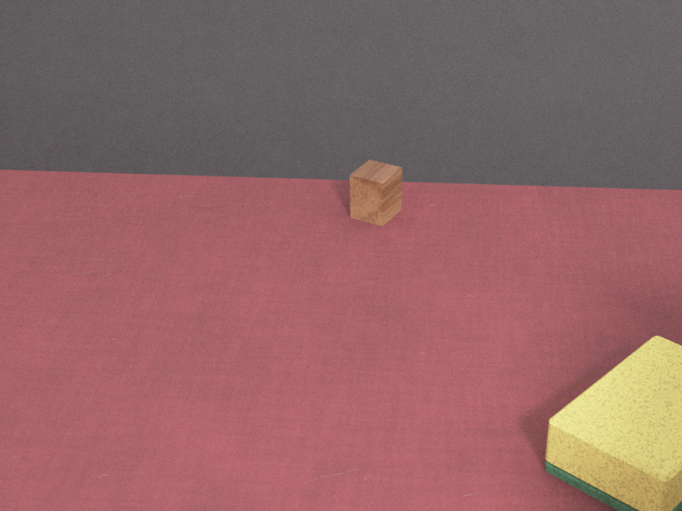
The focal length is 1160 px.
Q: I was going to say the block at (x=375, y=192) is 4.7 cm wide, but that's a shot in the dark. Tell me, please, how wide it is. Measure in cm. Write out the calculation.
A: Distance from the camera ≈ 83.2 cm
Opposite edges: (350, 192), (401, 193)
Size in the image = sqrt((401 - 350)^2 + (193 - 192)^2) = 51 px
Actual size = distance from the camera * size in the image / focal length = 83.2 * 51 / 1160 = 3.7 cm
